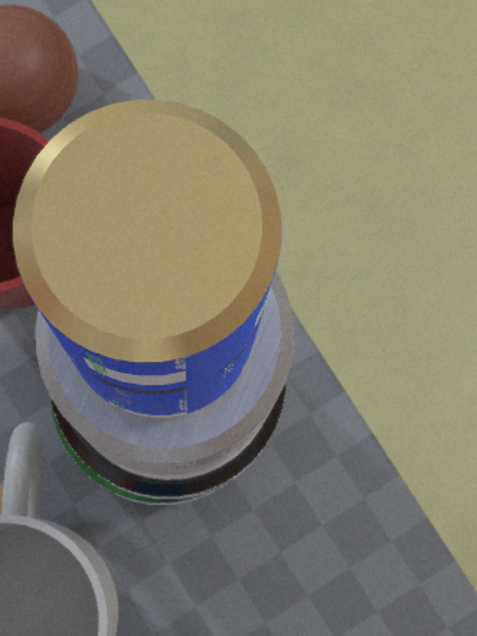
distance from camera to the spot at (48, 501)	62.5 cm
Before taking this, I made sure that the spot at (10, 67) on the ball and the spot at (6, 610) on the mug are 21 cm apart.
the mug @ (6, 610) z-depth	57.8 cm
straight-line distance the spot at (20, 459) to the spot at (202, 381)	21.6 cm
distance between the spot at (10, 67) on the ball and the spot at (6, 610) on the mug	21 cm
